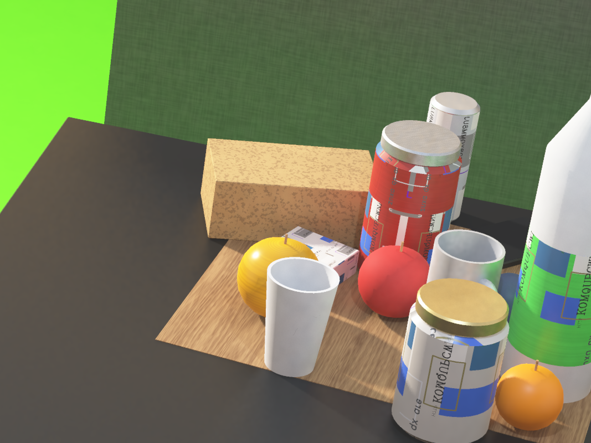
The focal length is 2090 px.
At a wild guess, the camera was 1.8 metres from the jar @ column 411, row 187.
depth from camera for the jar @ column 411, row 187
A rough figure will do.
2 metres
